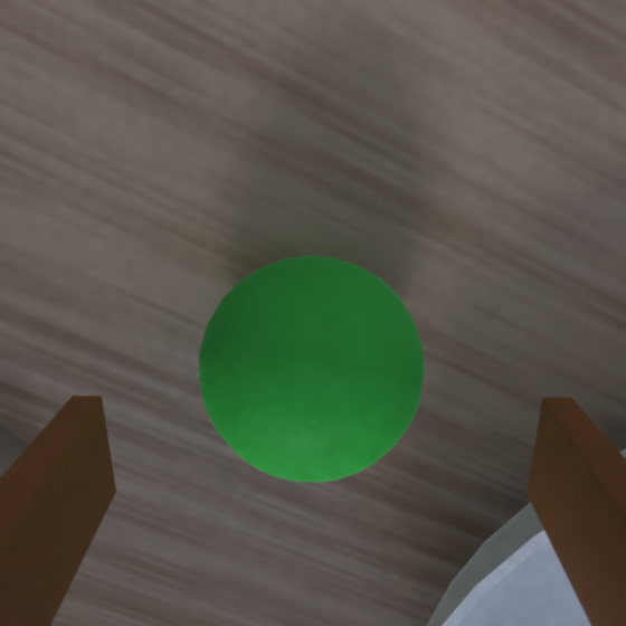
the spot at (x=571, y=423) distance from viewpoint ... 4.1 inches
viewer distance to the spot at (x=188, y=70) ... 5.5 inches
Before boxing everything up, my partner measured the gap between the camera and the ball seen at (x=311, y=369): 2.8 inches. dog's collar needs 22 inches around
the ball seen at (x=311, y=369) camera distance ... 2.8 inches
